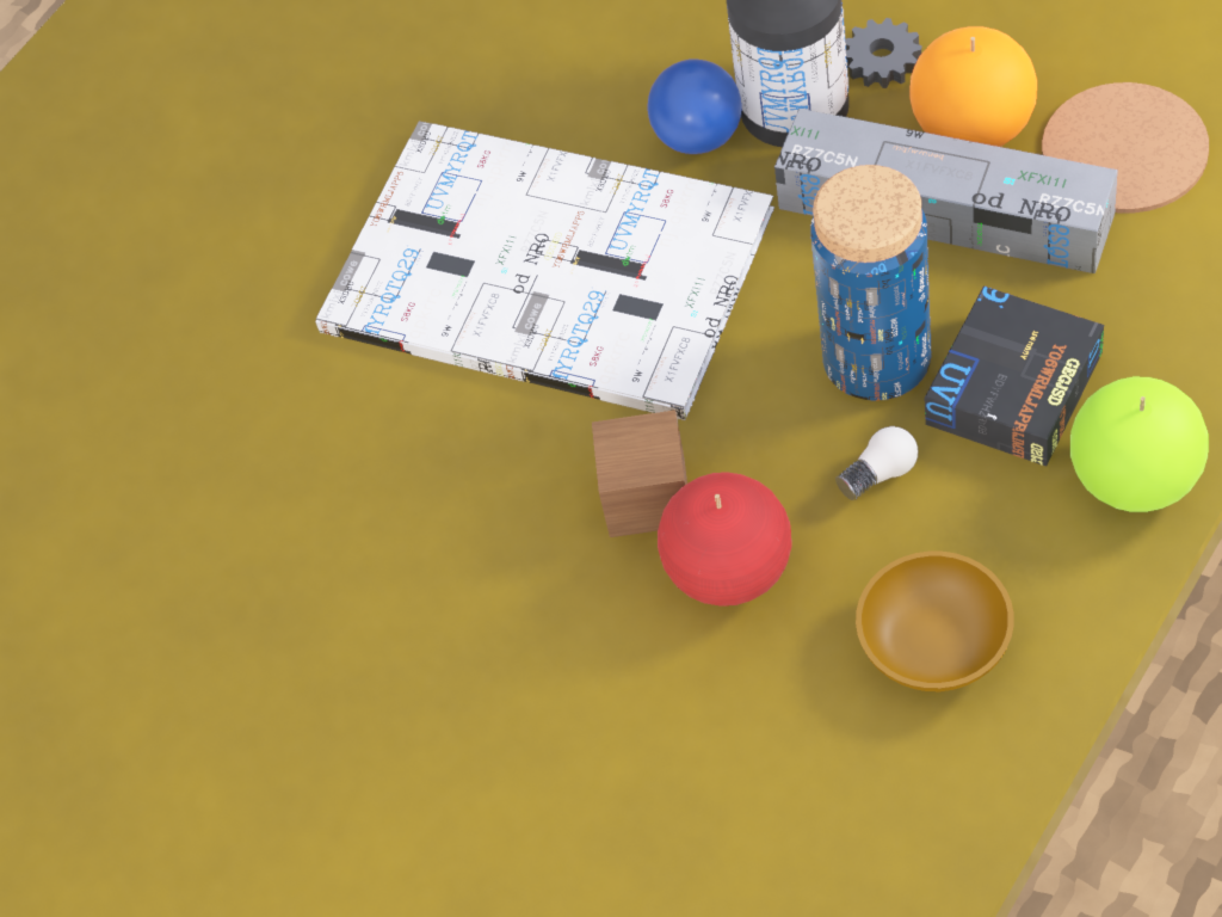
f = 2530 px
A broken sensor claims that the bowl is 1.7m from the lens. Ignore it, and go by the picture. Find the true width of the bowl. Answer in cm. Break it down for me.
Depth ≈ 132.3 cm
Endpoints: (856, 621), (1013, 621)
Size in pixels = 1013 - 856 = 157 px
Actual size = depth × size in pixels / focal length = 132.3 × 157 / 2530 = 8.2 cm
